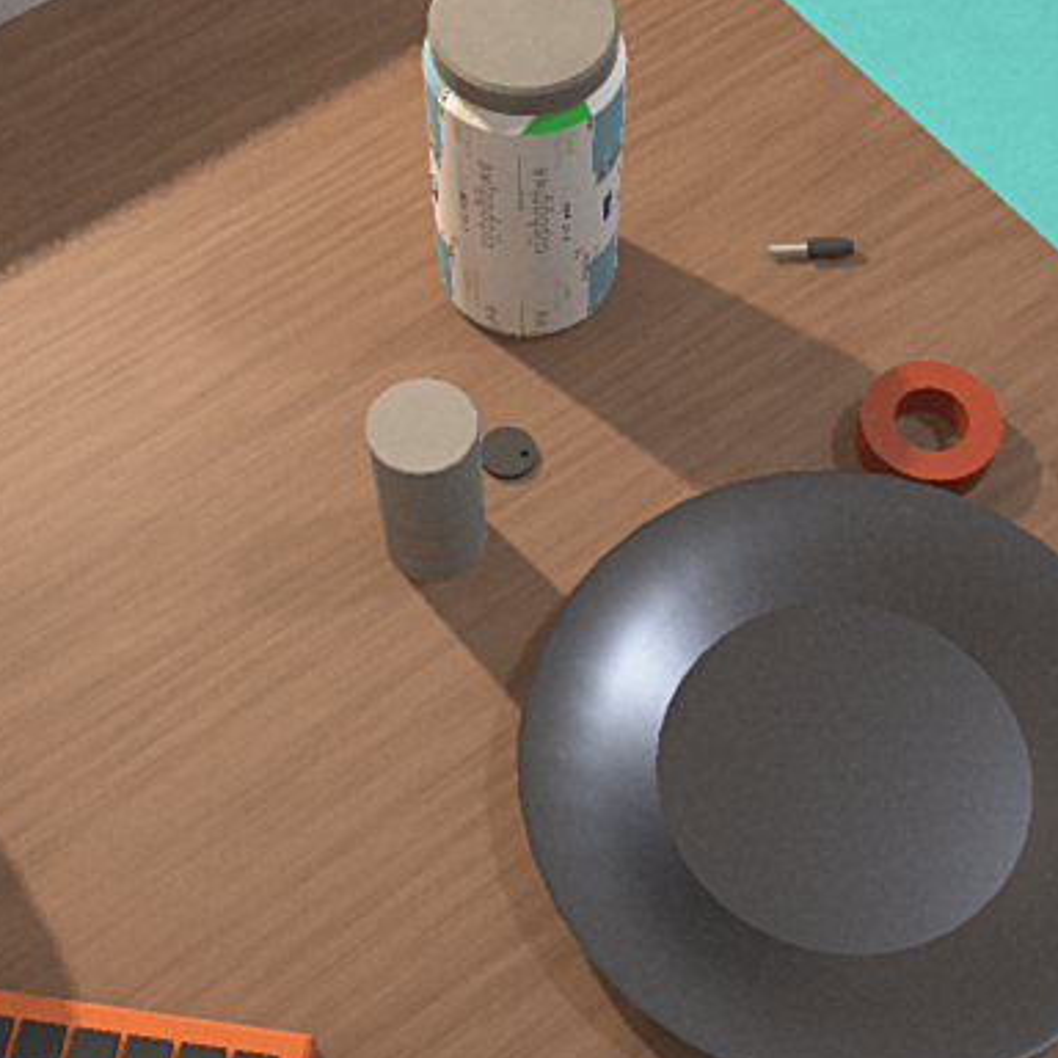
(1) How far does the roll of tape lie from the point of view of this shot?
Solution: 76.9 centimetres.
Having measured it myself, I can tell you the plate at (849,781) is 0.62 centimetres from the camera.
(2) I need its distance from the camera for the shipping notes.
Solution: I think there's been a mix-up: it looks like 69.5 centimetres, not 0.62 centimetres.
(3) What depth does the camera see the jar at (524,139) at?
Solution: 67.5 centimetres.
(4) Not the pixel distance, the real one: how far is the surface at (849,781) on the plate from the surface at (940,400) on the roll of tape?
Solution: 17.8 centimetres.
